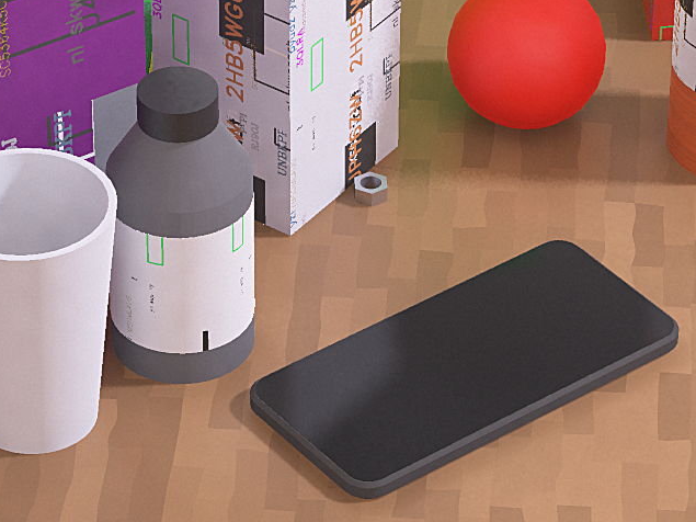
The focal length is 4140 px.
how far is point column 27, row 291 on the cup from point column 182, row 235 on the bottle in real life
7cm
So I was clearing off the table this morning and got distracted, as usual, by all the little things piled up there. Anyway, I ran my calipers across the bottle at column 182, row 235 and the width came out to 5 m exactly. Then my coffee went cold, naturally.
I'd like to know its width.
It looks closer to 5cm, so I'd double-check that 5 m.
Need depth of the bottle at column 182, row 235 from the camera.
152cm
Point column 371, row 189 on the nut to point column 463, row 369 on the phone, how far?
12cm
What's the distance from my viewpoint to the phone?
156cm
